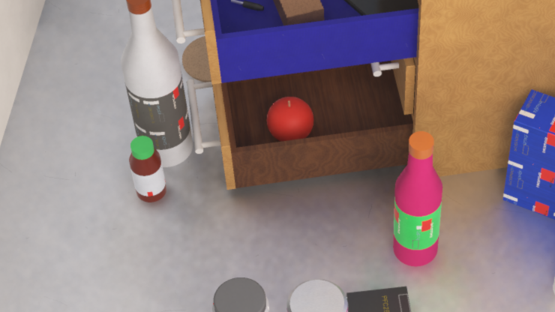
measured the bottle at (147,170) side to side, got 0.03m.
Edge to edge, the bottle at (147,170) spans 0.03m.
